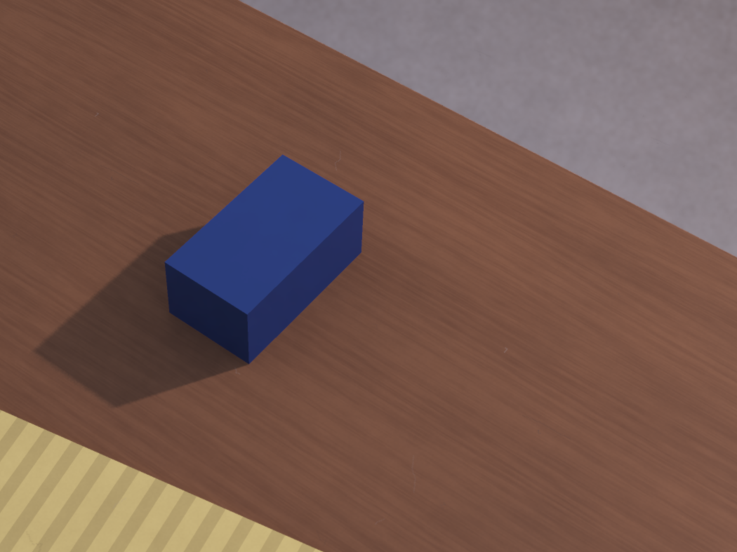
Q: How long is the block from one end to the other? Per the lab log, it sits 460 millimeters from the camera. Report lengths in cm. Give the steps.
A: Distance from the camera = 46.0 cm (given)
Opposite edges: (193, 327), (335, 185)
Apparent size = sqrt((335 - 193)^2 + (327 - 185)^2) = 201 px
Focal length ≈ 1650 px
Physical size = distance from the camera * apparent size / focal length = 46.0 * 201 / 1650 = 5.6 cm
